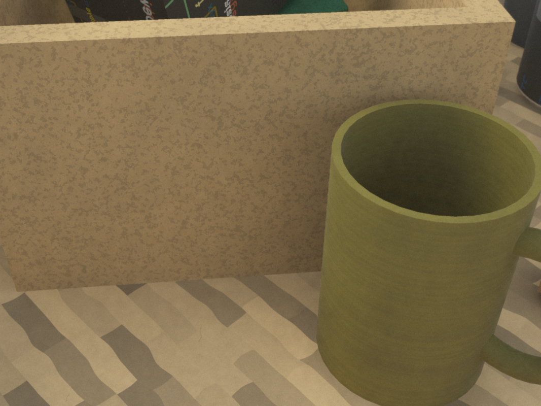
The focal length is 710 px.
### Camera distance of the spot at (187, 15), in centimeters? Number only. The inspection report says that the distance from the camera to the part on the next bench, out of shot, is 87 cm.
30

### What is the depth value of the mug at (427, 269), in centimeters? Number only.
22

